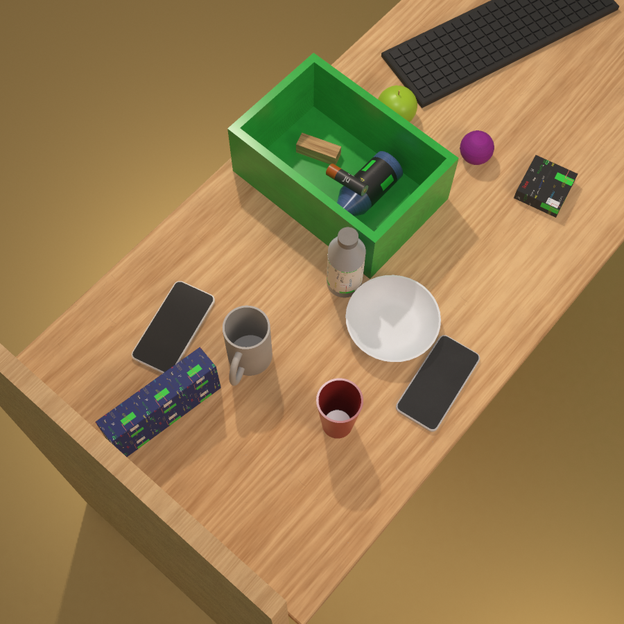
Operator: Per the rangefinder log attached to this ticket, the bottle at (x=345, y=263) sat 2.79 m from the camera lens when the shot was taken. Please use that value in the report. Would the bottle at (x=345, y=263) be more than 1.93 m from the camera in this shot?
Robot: yes
